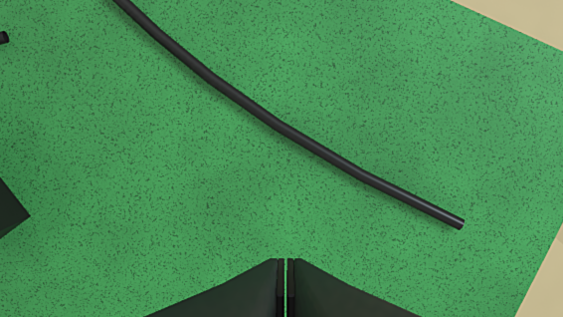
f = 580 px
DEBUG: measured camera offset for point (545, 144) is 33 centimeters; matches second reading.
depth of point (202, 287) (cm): 34.5
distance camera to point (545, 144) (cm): 33
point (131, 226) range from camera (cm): 34.2
